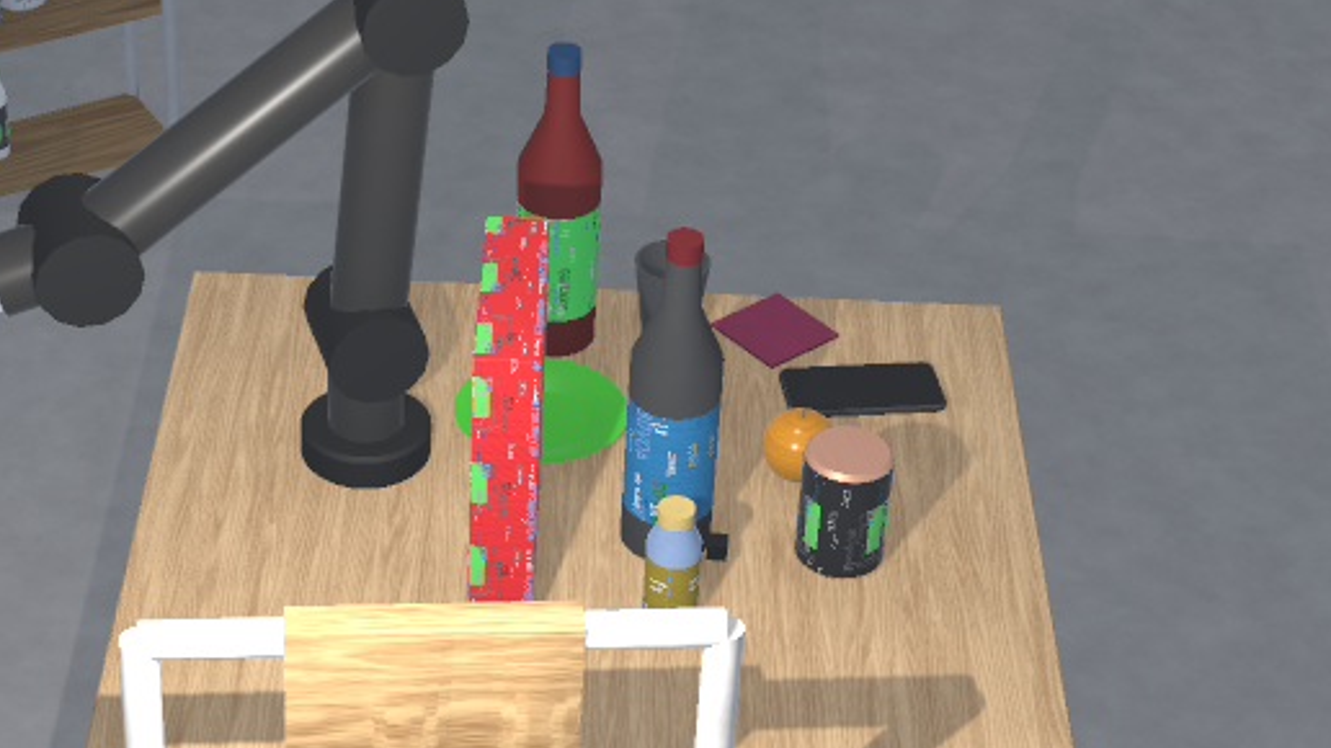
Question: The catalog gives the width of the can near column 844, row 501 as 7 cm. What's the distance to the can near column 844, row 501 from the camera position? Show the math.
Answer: Physical span: about 7.0 cm, as given
Opposite edges: (802, 498), (889, 507)
Apparent span = sqrt((889 - 802)^2 + (507 - 498)^2) = 87 px
Focal length: about 2980 px
Distance from the camera = focal length * physical span / apparent span = 2980 * 7.0 / 87 = 239.8 cm
